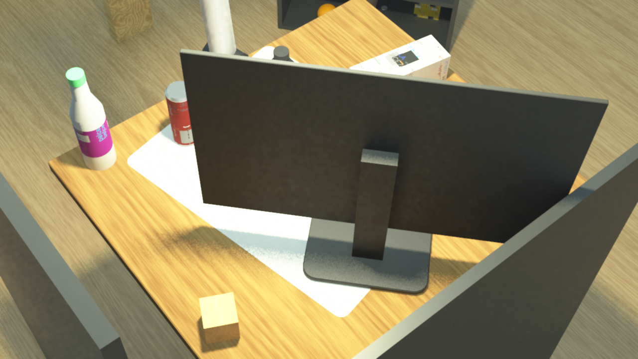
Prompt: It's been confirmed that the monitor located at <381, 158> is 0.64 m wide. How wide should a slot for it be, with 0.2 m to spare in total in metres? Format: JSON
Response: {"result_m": 0.84}

